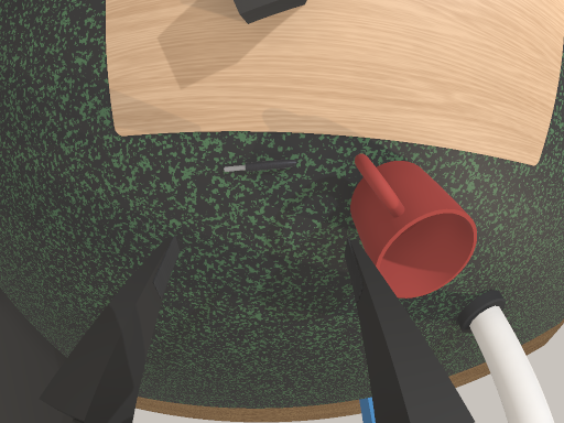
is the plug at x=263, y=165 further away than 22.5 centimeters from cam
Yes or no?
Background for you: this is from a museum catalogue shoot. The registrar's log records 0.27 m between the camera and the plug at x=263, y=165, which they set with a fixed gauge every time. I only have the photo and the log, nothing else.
yes
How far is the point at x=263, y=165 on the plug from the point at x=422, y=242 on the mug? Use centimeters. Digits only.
21
